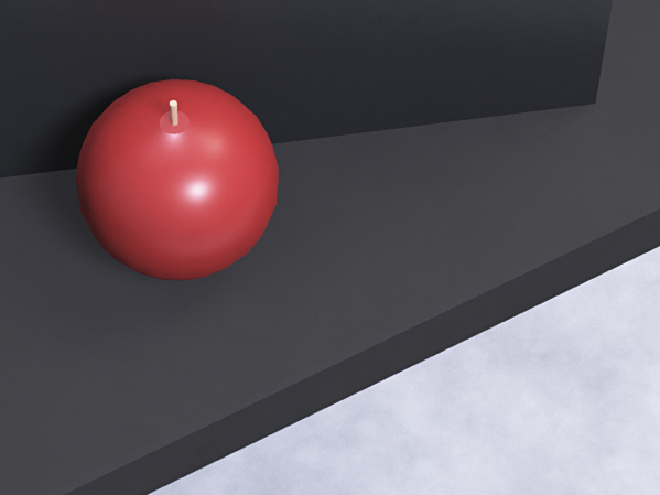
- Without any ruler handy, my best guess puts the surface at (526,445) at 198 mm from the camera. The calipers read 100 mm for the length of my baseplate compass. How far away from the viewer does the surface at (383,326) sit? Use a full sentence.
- The scene depth at the surface at (383,326) is 856 mm.
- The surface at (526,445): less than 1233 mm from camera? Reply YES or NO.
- NO
